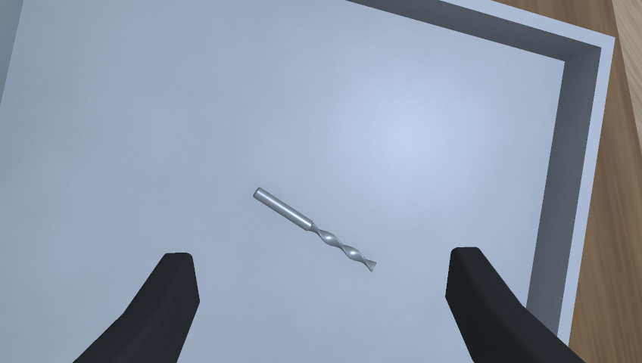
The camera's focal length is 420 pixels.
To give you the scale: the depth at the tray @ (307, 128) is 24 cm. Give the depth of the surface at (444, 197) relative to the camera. 25.6 cm.
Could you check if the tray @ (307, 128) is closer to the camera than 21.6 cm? No.
